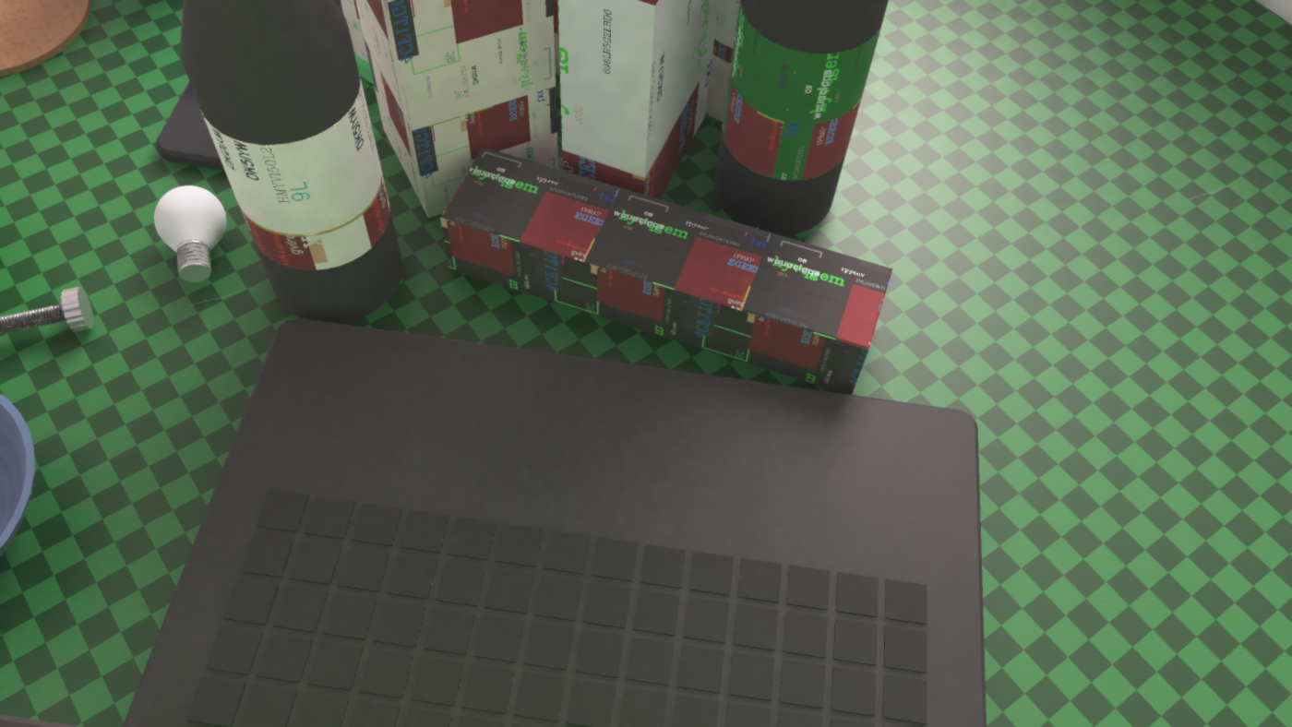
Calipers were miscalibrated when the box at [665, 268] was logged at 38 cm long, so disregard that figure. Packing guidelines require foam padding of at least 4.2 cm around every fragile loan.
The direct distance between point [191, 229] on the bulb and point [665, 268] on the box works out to 21.4 cm.
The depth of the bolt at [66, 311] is 48.2 cm.
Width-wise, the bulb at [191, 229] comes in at 2.8 cm.
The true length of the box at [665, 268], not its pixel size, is 19.4 cm.
